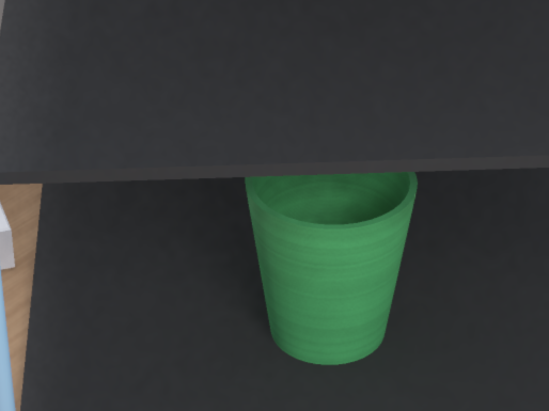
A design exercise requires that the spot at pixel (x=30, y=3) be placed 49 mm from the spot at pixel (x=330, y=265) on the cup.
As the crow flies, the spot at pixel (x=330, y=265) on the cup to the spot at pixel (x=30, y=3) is 159 mm.
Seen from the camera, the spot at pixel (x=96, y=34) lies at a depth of 663 mm.
